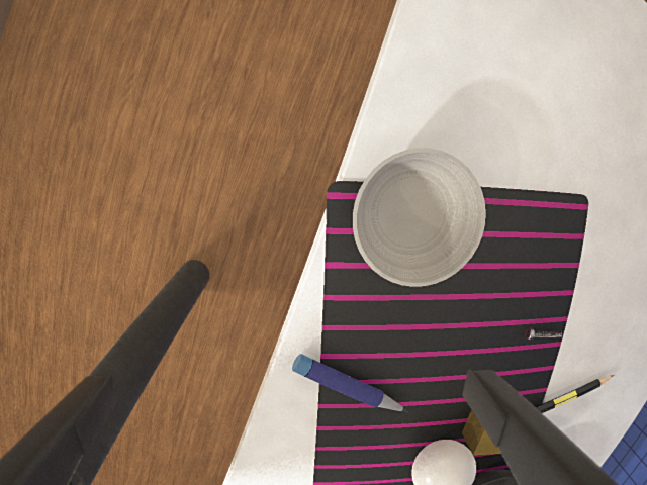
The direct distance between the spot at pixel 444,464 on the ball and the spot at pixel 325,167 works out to 85 cm.
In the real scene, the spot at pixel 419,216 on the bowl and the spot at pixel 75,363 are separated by 135 cm, point to point.
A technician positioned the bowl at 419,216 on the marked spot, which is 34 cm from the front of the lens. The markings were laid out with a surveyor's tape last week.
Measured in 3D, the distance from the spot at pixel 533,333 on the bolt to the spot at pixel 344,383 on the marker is 20 cm.
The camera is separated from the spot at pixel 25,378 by 127 cm.
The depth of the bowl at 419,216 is 34 cm.
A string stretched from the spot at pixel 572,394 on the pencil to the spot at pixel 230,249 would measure 99 cm.
